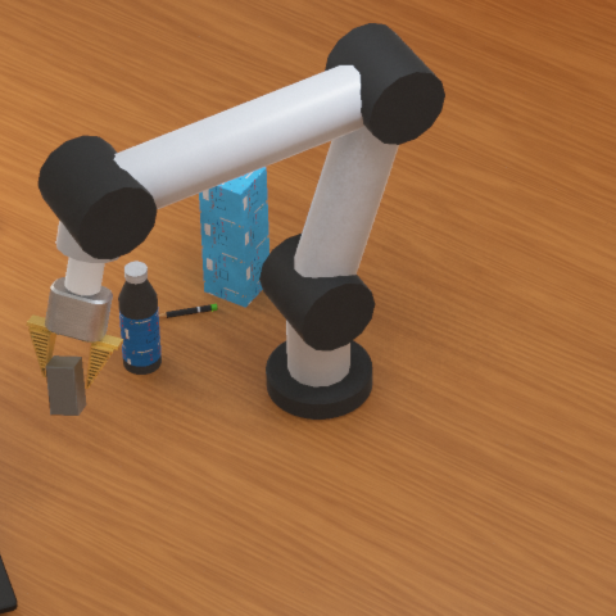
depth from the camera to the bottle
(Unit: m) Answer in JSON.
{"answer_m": 4.66}
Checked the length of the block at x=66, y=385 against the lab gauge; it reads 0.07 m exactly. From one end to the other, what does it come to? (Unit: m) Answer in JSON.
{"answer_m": 0.07}
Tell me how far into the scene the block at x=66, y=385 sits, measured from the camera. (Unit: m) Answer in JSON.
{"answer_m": 4.21}
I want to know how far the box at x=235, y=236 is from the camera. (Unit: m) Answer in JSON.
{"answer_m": 4.49}
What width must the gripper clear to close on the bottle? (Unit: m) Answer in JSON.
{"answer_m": 0.05}
